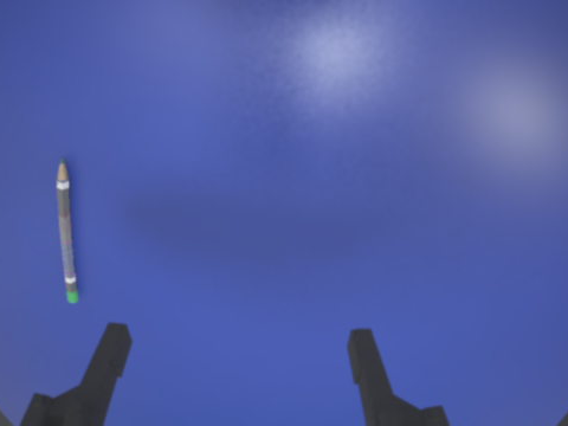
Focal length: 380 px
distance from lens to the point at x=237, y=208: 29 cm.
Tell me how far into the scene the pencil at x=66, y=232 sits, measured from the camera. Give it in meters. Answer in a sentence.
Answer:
The camera is 0.304 m from the pencil at x=66, y=232.
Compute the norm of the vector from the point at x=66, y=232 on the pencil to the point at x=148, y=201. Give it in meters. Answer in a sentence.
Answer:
It comes to 0.093 m.
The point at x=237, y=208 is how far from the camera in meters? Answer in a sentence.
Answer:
The stated value is 0.29 m.
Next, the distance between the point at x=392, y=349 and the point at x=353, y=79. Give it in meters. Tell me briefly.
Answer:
0.265 m
